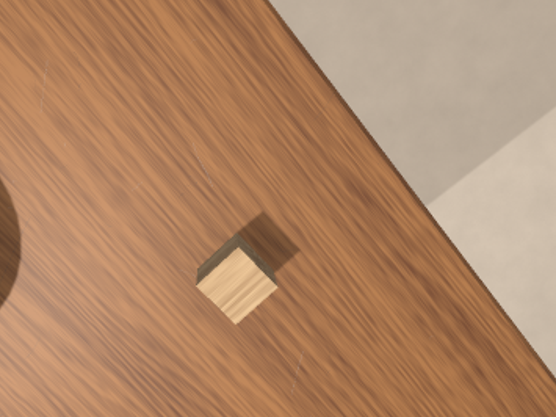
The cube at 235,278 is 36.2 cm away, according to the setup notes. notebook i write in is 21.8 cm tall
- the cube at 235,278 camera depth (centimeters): 36.2
